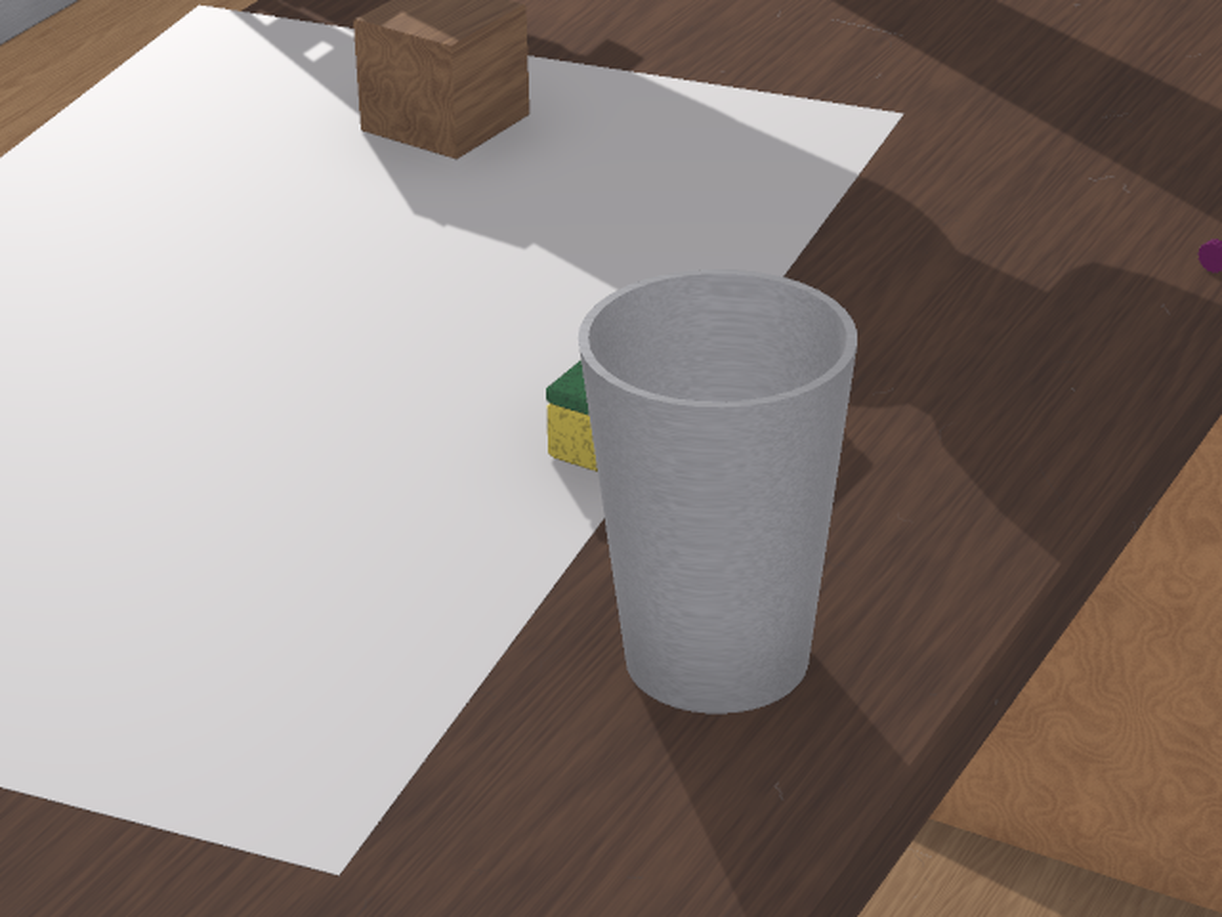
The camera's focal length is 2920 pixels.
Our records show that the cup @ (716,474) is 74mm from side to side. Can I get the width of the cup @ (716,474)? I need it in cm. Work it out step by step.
Physical size = 7.4 cm (given)
So the width is 7.4 cm.
